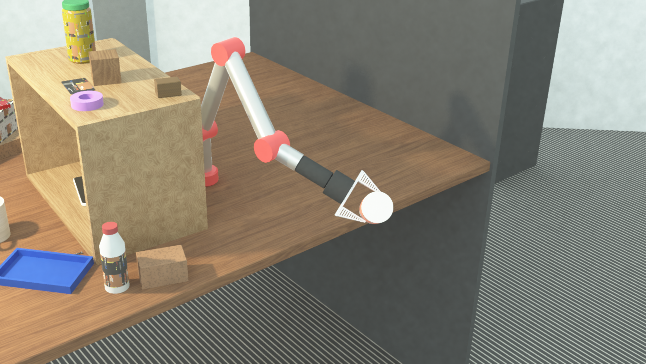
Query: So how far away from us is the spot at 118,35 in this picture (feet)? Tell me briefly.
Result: The spot at 118,35 sits 13.9 feet from the camera.
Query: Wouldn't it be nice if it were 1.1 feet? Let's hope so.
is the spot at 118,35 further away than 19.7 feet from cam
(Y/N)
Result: N.
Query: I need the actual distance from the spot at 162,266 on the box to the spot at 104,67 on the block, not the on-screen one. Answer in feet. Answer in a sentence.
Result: The vector from the spot at 162,266 on the box to the spot at 104,67 on the block has a length of 1.5 feet.
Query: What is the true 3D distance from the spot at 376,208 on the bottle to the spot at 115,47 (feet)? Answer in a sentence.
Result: Taking depth into account, the spot at 376,208 on the bottle and the spot at 115,47 are 2.7 feet apart.
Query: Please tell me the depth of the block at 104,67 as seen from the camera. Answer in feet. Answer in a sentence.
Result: Seen from the camera, the block at 104,67 lies at a depth of 5.7 feet.
